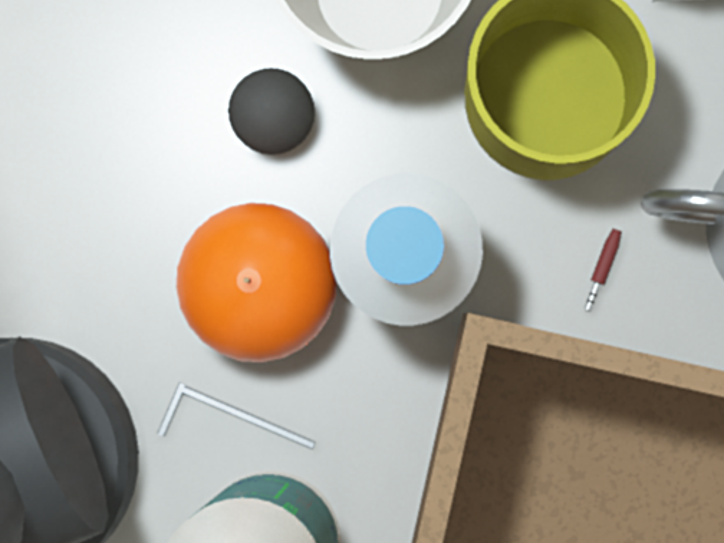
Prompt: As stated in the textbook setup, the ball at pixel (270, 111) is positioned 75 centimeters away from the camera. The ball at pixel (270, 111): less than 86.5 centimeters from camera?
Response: yes

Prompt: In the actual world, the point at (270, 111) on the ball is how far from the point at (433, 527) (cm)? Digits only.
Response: 20.5

